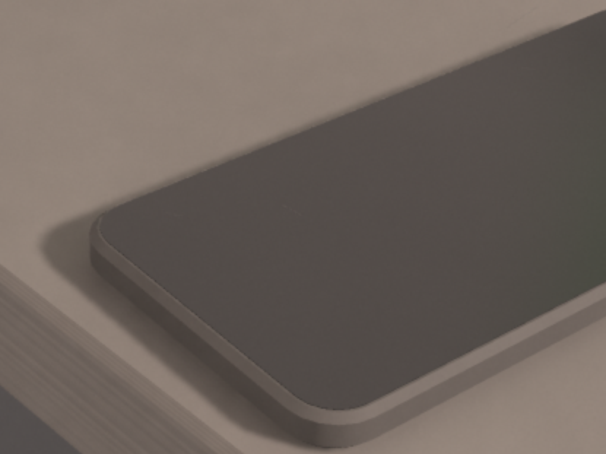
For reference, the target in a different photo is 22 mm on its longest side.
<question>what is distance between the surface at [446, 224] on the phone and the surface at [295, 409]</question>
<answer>61 mm</answer>
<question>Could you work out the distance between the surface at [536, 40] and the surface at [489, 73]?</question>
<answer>19 mm</answer>
